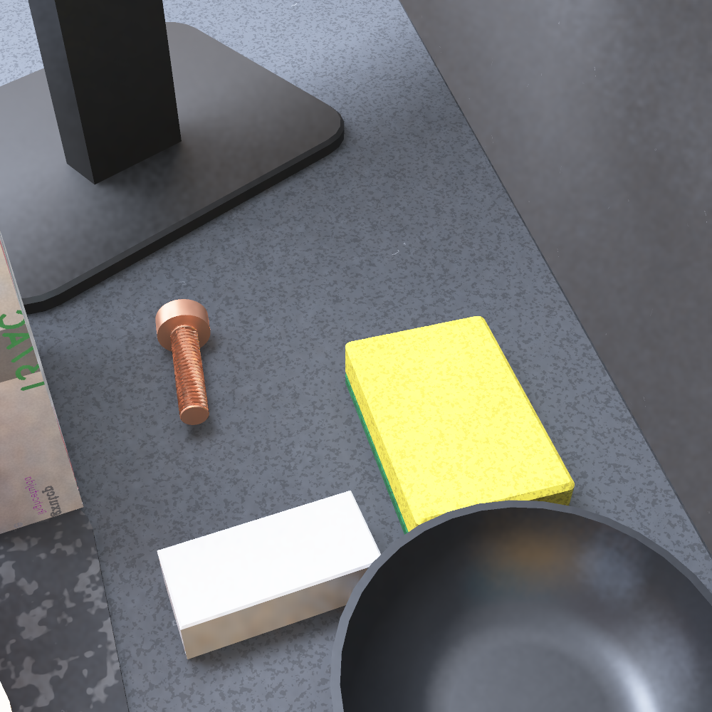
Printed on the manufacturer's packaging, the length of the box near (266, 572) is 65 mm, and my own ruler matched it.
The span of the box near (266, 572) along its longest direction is 65 mm.
